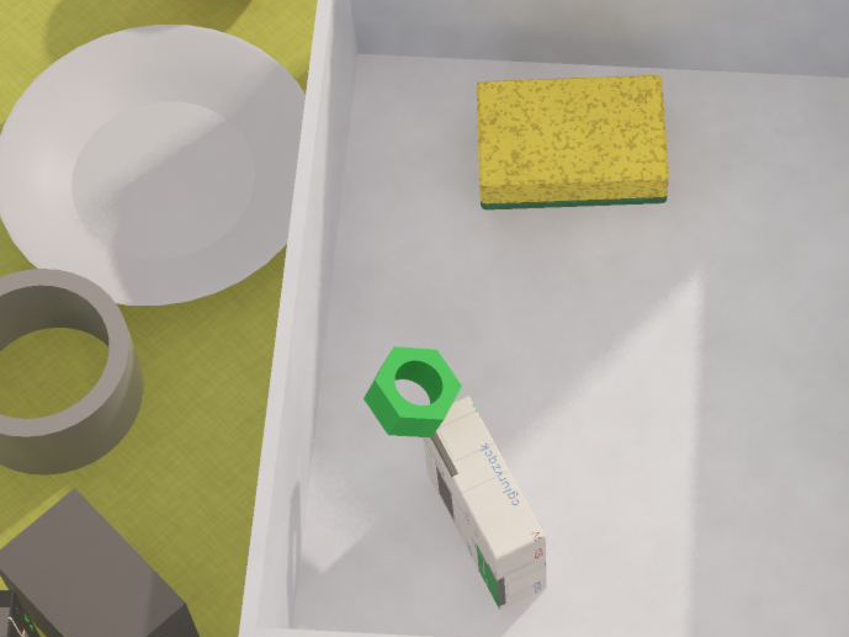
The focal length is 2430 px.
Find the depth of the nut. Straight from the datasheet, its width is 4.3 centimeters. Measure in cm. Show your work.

True span ≈ 4.3 cm (your figure)
Opposite edges: (378, 373), (447, 412)
Apparent span = √((447 − 378)² + (412 − 373)²) = 79 px
Distance = focal length × true span / apparent span = 2430 × 4.3 / 79 = 132.3 cm
